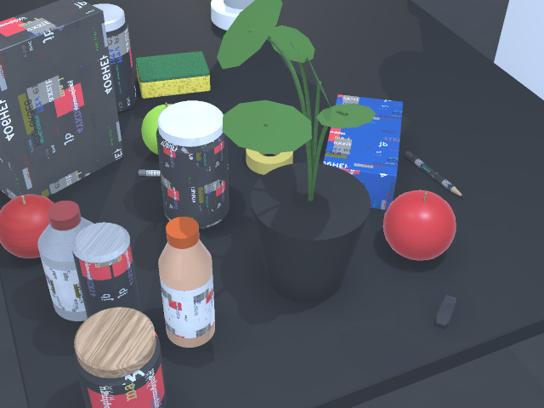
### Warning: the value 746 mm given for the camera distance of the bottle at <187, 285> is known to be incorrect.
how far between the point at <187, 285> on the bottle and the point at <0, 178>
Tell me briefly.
356 mm or so.

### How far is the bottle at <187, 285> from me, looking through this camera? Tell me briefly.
Maybe 675 mm.

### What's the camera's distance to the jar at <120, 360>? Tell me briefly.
596 mm from the camera.

